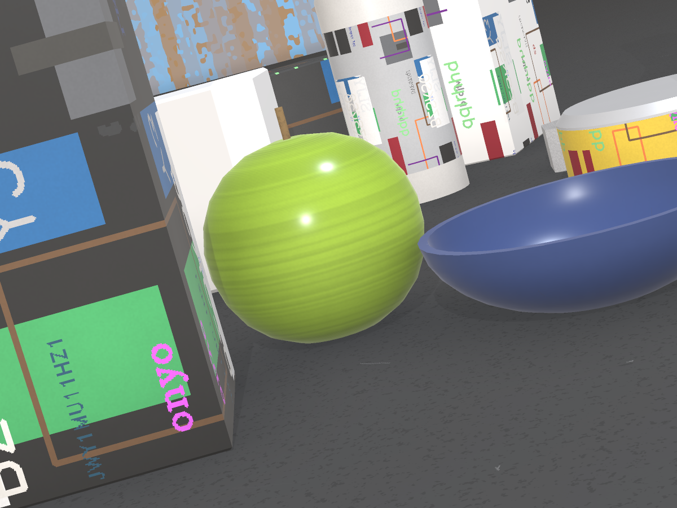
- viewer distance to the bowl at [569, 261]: 36 cm
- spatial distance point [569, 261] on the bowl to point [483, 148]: 38.2 cm
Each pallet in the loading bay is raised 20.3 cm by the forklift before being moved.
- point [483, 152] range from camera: 73.8 cm
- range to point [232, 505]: 31 cm
